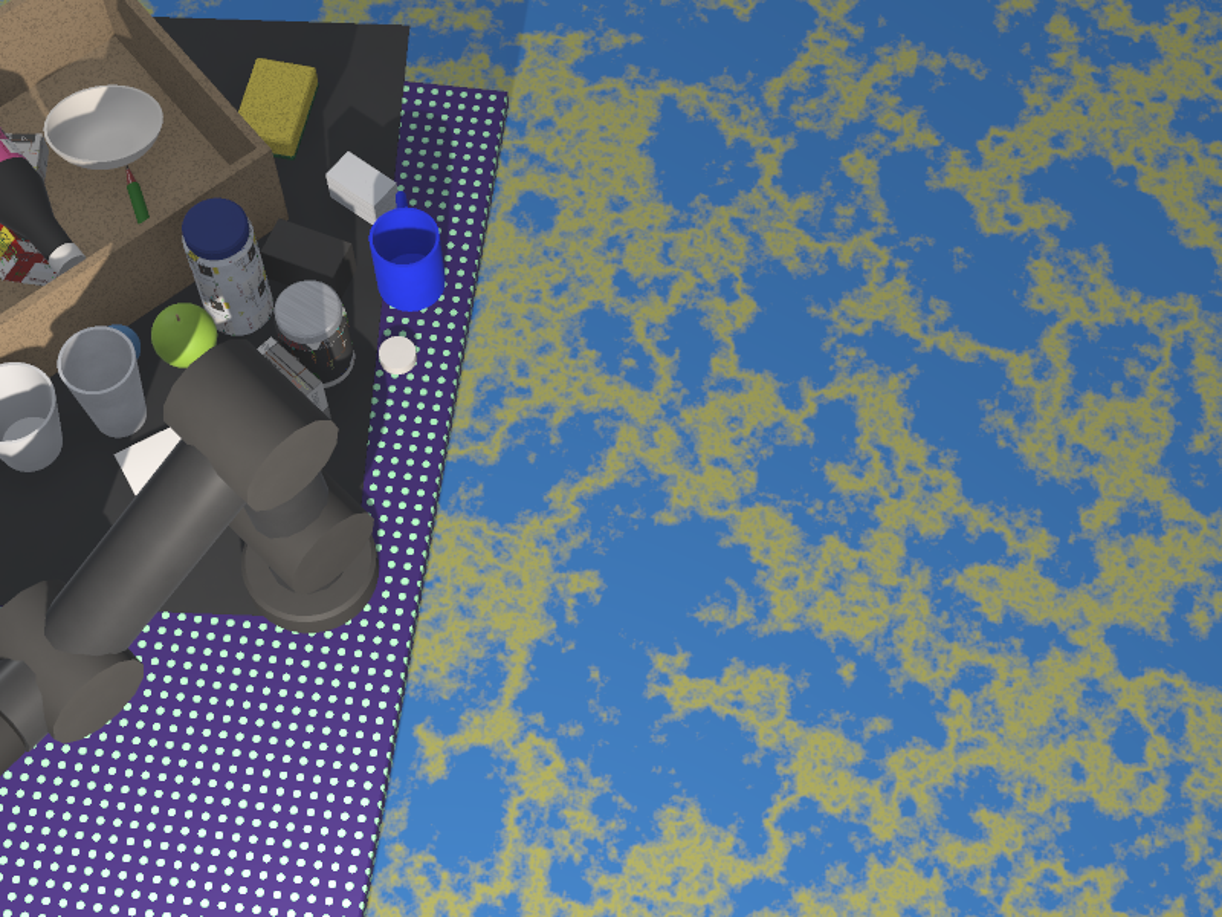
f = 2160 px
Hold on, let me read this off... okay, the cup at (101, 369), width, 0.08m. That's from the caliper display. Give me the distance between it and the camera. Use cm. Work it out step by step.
Physical span = 8.0 cm (given)
Endpoints: (75, 333), (142, 422)
Span in pixels = √((142 − 75)² + (422 − 333)²) = 111 px
Depth = focal length × physical span / span in pixels = 2160 × 8.0 / 111 = 155.7 cm
